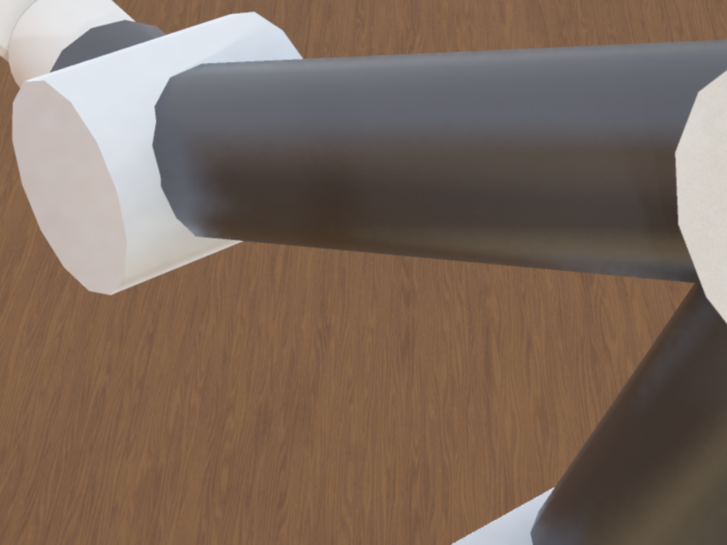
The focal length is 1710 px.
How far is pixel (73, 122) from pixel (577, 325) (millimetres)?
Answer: 1665 mm
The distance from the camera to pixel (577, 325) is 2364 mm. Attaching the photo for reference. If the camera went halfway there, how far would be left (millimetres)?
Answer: 1182 mm
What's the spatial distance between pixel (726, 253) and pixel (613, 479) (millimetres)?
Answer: 146 mm
